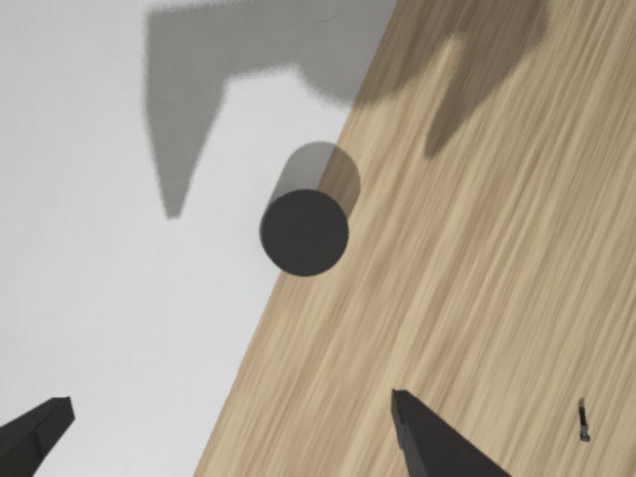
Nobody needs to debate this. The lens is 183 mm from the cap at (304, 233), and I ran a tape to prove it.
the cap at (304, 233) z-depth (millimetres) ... 183
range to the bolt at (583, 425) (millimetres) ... 242
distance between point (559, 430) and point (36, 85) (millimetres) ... 340
